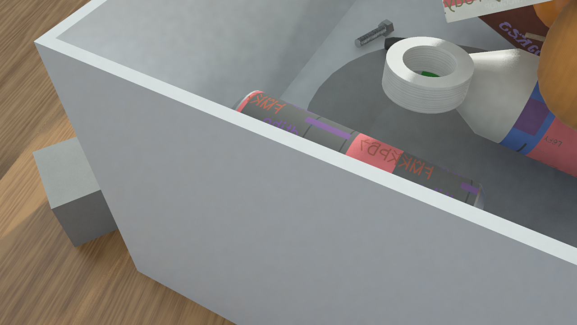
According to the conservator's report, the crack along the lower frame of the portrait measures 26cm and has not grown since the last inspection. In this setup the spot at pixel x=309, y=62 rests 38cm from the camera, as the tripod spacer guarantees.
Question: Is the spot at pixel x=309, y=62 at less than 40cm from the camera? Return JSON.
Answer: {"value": true}

